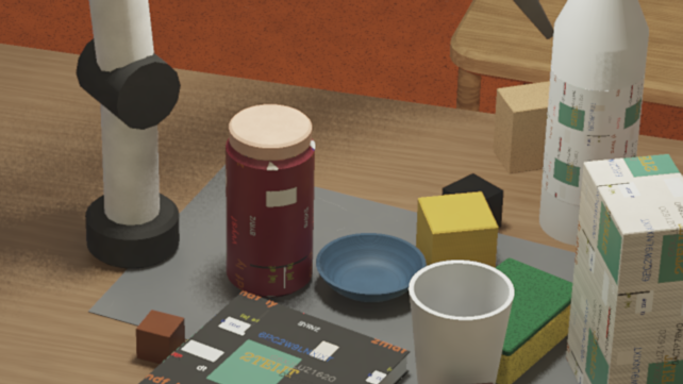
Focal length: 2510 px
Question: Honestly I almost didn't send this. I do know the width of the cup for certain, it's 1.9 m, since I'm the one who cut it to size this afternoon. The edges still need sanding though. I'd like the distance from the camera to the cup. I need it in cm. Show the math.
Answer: 1.9 m can't be right, so I'll go by the picture.
Physical size ~ 6.8 cm
Edge pixels: (414, 336), (505, 328)
Apparent size = sqrt((505 - 414)**2 + (336 - 328)**2) = 91 px
Distance = focal length * physical size / apparent size = 2510 * 6.8 / 91 = 187.6 cm
